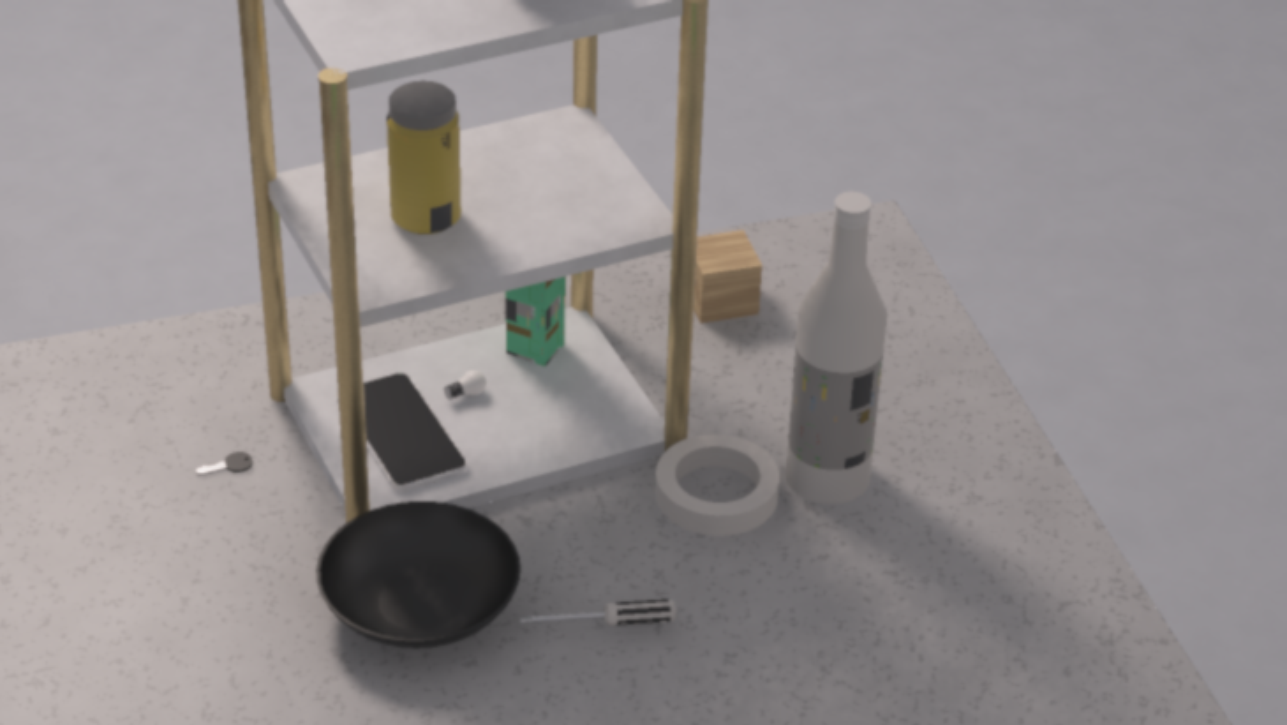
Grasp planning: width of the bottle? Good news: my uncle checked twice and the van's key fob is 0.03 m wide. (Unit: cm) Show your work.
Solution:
Distance from the camera ≈ 229.6 cm
Opposite edges: (795, 344), (881, 351)
Apparent span = sqrt((881 - 795)^2 + (351 - 344)^2) = 86 px
Focal length ≈ 2680 px
Physical span = distance from the camera * apparent span / focal length = 229.6 * 86 / 2680 = 7.4 cm
